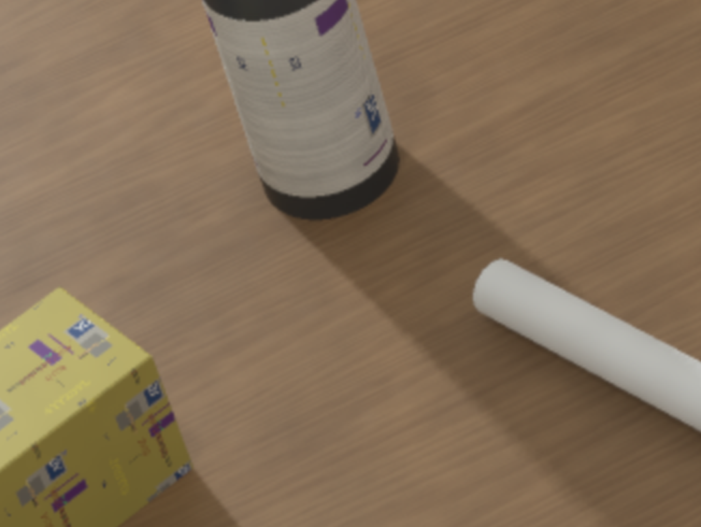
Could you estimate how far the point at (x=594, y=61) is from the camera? 1.55 meters.
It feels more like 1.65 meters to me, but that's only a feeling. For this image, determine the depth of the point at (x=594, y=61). 1.55 meters.
